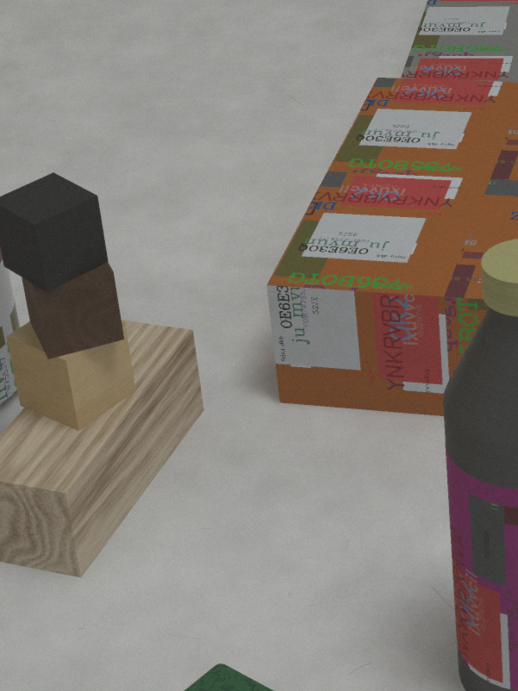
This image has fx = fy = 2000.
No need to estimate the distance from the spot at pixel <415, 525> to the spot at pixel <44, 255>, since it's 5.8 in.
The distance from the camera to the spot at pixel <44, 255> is 24.1 in.
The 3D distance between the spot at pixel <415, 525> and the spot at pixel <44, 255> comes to 5.8 in.
